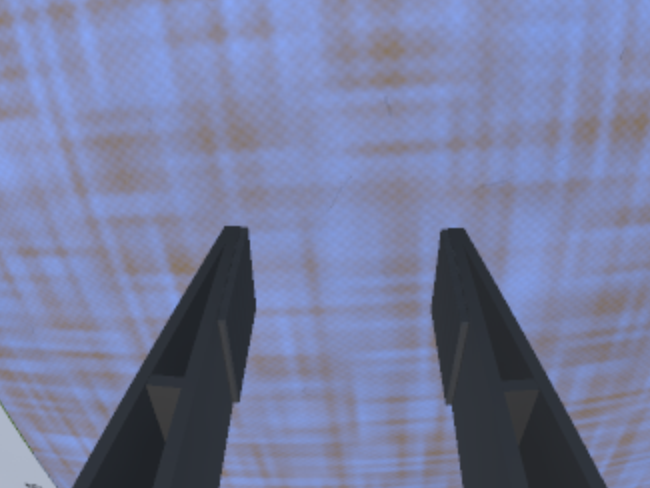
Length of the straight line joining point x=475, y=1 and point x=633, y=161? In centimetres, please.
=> 4.3 centimetres
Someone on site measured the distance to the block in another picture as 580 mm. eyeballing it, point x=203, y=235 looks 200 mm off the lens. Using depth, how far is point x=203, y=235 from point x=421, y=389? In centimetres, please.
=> 6.4 centimetres
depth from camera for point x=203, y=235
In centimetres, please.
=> 10.9 centimetres
